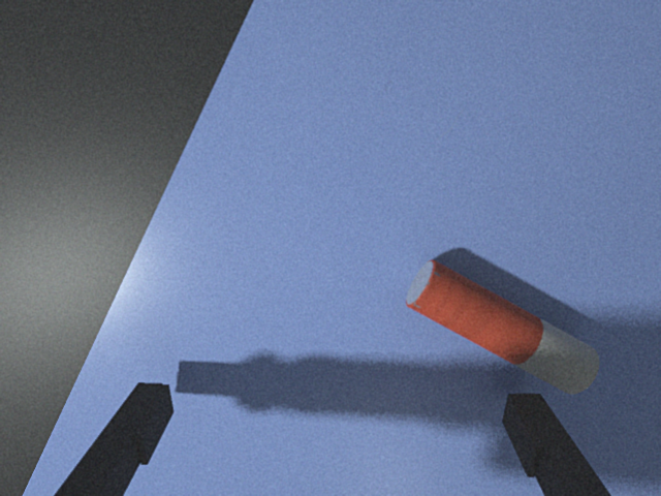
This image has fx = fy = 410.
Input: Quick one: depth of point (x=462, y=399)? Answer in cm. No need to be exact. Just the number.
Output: 12
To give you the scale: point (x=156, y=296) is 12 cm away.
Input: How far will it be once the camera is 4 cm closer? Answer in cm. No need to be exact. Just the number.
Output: 8
